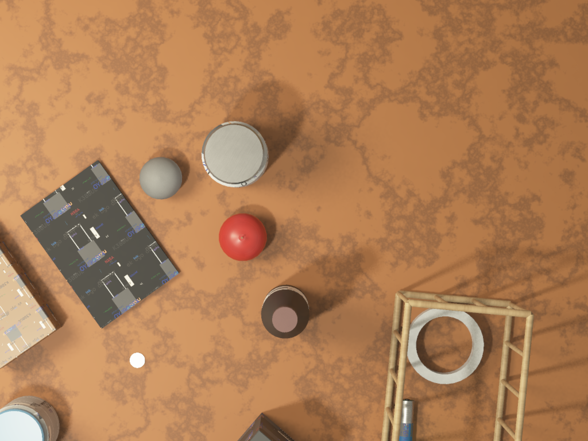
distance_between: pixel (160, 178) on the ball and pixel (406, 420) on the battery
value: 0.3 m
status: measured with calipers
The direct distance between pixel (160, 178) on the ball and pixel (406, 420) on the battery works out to 0.3 m.
